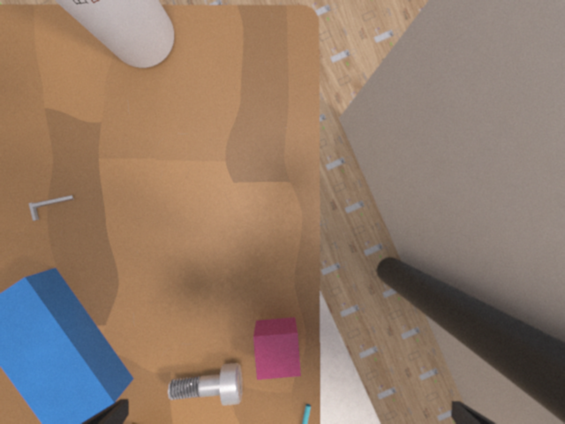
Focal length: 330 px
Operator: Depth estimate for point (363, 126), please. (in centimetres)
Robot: About 89.1 cm
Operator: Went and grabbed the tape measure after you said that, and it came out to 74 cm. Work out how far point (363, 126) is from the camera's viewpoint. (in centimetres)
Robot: 74 cm
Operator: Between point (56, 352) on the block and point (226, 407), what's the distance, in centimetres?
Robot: About 12 cm
